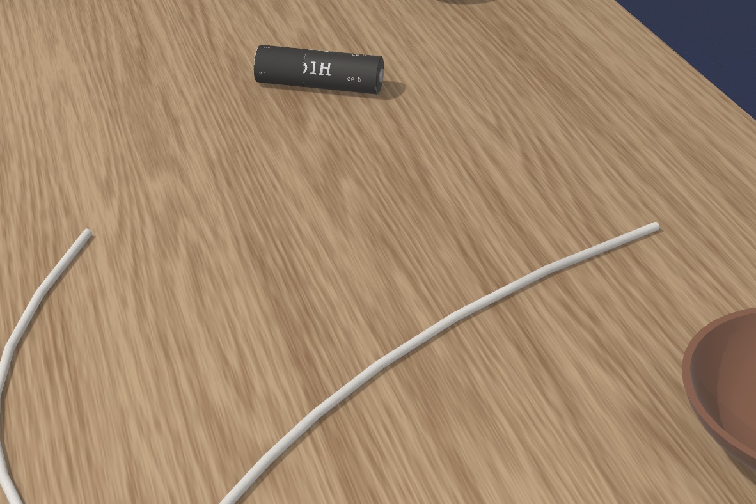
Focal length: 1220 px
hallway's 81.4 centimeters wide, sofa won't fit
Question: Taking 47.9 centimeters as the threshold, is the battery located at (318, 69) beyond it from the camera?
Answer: Yes

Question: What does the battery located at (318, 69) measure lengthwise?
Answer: 7.3 centimeters

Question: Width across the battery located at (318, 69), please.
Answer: 2 centimeters

